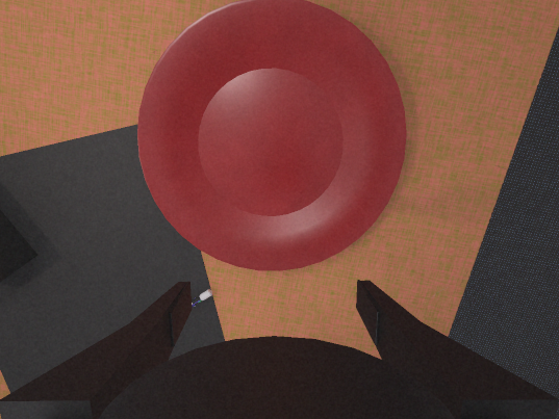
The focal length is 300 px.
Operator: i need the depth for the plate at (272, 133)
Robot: About 30.7 cm
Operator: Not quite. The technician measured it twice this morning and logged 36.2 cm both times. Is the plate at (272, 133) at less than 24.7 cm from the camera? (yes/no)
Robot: No
